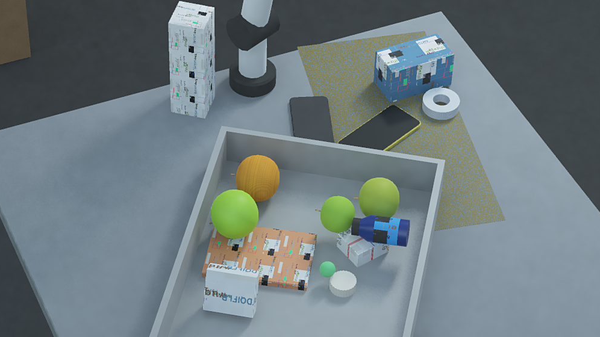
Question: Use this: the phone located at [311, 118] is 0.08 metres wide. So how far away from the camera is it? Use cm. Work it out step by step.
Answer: Real span = 8.0 cm (from the question)
Edges: (292, 122), (330, 118)
Span in the image = √((330 − 292)² + (122 − 118)²) = 38 px
Focal length ≈ 1790 px
Depth = focal length × real span / span in the image = 1790 × 8.0 / 38 = 376.8 cm
